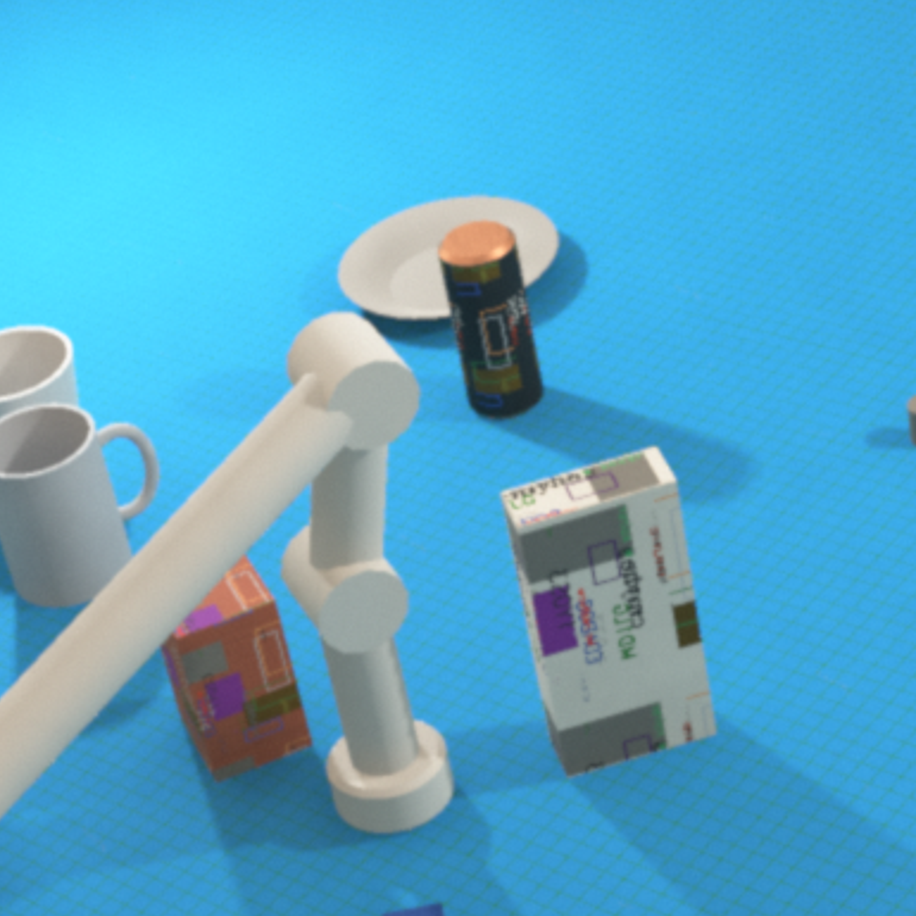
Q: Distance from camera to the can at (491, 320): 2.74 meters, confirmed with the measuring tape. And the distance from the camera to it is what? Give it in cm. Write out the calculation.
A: Depth: about 274.0 cm (your figure)
There's nothing to calculate: the depth is 274.0 cm.
